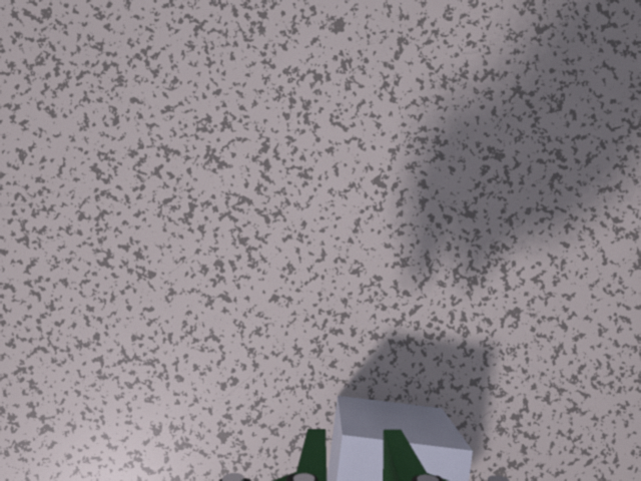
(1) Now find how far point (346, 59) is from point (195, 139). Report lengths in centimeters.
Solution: 7.6 centimeters
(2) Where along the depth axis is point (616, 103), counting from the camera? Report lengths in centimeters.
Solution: 23.7 centimeters
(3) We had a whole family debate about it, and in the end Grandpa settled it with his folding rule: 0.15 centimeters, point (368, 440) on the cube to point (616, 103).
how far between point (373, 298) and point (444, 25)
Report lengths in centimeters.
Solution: 12.5 centimeters
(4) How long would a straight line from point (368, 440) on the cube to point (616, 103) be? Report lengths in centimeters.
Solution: That 0.15 centimeters doesn't fit this picture. I'd estimate 18.2 centimeters.
